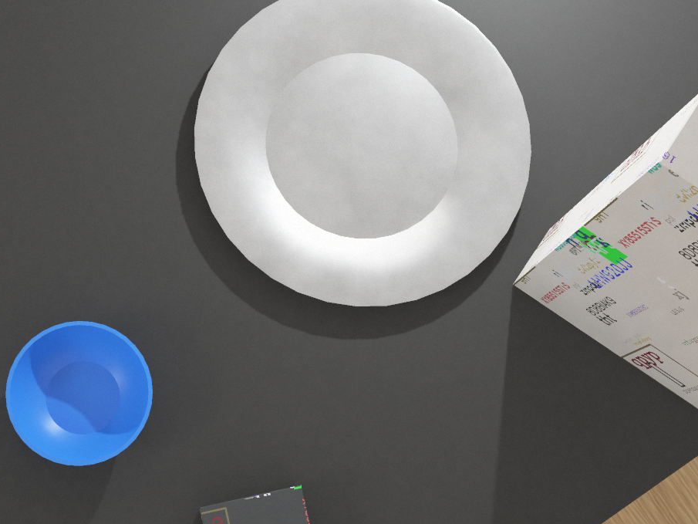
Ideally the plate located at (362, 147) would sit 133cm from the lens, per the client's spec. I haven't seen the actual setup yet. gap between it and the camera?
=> about 97.7cm
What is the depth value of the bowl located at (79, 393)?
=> about 93.2cm
